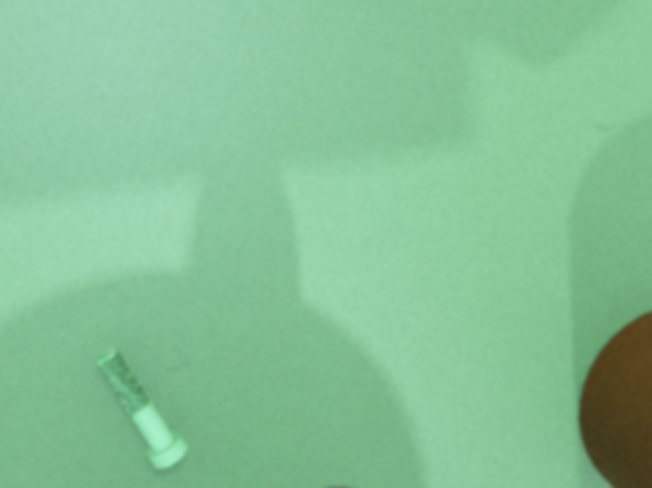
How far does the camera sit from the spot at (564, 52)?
7.7 inches.
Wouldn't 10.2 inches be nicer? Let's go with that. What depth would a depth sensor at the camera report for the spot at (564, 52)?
7.7 inches.
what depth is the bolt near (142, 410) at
7.5 inches.
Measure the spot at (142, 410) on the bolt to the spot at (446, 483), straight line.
2.1 inches.
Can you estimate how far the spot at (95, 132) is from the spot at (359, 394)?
2.4 inches.
